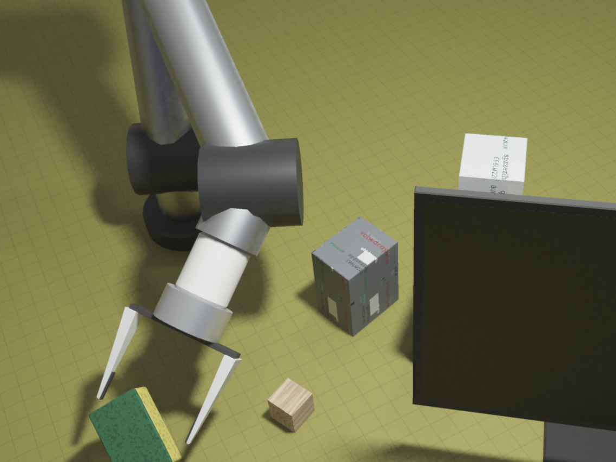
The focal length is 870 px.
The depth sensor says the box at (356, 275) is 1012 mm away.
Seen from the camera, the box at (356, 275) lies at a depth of 1012 mm.
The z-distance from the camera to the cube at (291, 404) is 983 mm.
